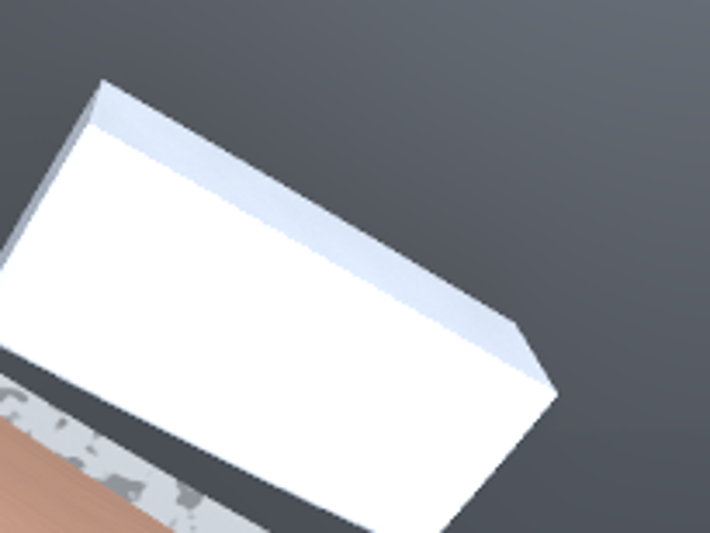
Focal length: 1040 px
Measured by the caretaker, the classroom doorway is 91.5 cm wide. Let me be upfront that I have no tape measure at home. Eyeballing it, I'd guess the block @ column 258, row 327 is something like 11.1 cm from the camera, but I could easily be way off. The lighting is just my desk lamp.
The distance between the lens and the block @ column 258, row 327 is 14.9 cm.
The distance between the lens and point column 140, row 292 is 14.4 cm.
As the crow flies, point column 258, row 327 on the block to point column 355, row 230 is 3.1 cm.
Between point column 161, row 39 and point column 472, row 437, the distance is 7.9 cm.
